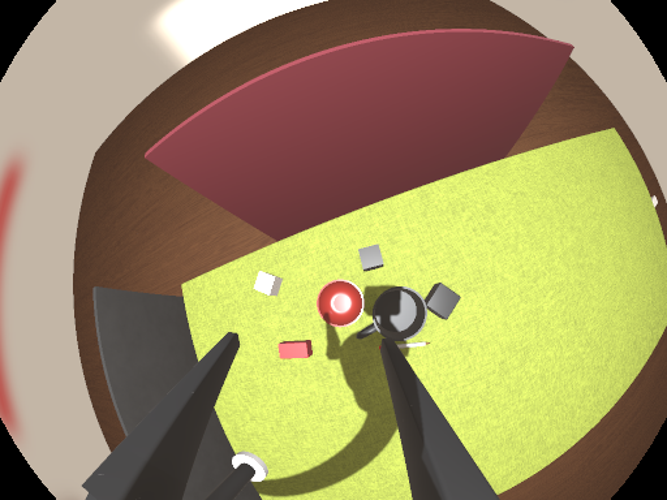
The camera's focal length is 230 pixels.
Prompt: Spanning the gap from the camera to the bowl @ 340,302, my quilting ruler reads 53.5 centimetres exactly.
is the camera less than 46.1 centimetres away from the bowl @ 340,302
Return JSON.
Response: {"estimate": false}

